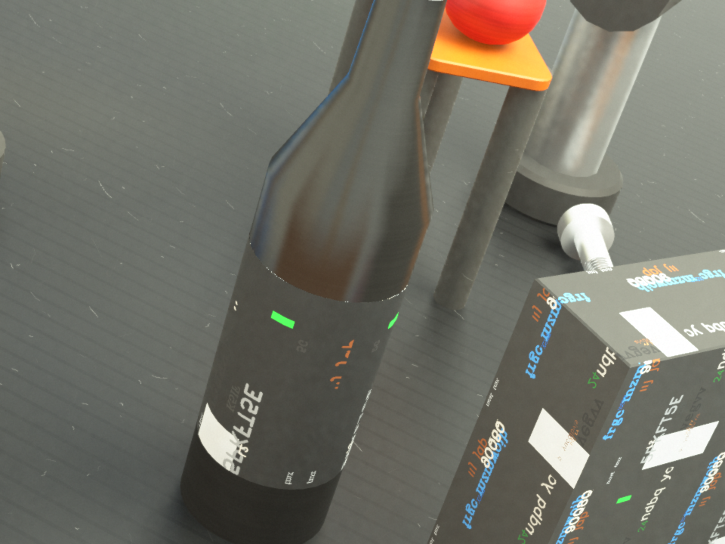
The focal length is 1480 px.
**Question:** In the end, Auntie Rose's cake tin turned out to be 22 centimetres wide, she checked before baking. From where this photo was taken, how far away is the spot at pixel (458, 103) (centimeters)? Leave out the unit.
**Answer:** 122.7

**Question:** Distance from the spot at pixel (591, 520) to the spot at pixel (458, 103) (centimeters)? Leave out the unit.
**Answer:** 63.4

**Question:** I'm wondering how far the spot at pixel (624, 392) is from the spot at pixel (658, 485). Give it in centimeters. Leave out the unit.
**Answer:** 8.6

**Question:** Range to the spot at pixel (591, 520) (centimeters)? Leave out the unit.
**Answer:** 64.4

